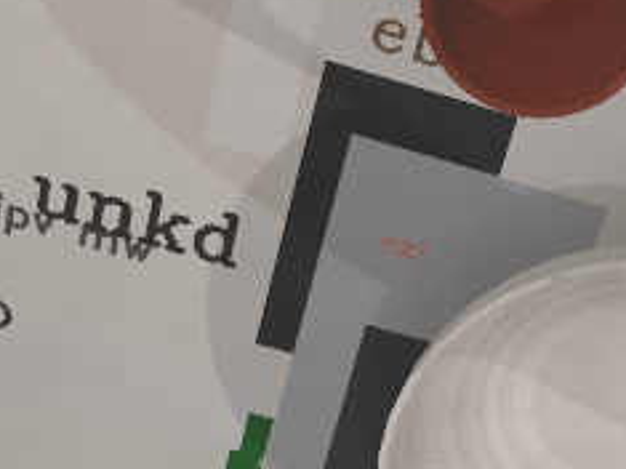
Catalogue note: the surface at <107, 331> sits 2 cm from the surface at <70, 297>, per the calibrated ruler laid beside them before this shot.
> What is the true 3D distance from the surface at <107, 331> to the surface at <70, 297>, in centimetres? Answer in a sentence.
The vector from the surface at <107, 331> to the surface at <70, 297> has a length of 2 cm.
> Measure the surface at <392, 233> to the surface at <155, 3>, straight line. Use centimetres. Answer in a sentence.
The 3D distance between the surface at <392, 233> and the surface at <155, 3> comes to 11.9 cm.
